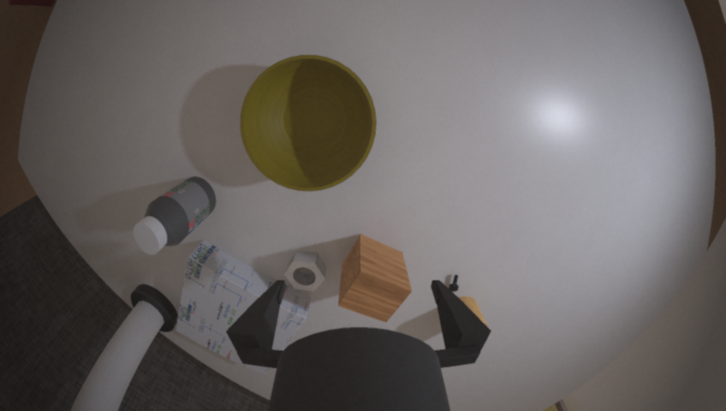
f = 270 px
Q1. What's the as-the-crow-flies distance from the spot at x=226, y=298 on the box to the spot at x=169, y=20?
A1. 31 cm.

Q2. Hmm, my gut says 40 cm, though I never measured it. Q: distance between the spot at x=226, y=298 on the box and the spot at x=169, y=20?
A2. 31 cm.

